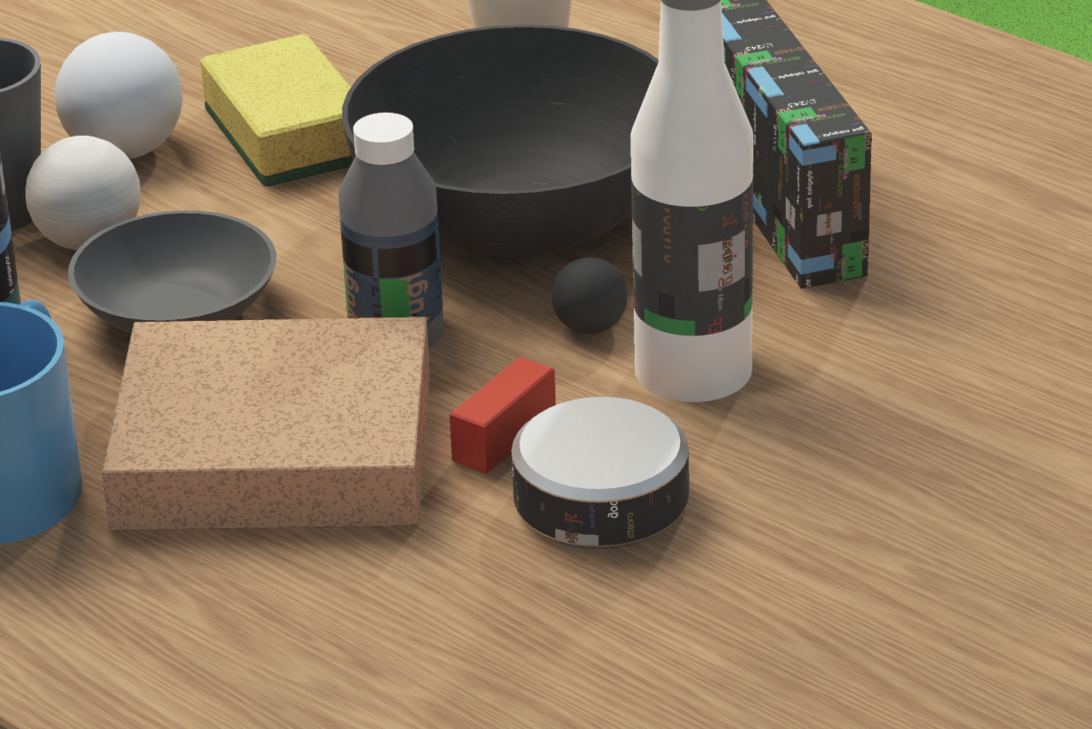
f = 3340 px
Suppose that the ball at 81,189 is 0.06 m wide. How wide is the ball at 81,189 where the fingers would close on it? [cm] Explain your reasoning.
True span = 6.0 cm (given)
There's nothing to calculate: the width is 6.0 cm.
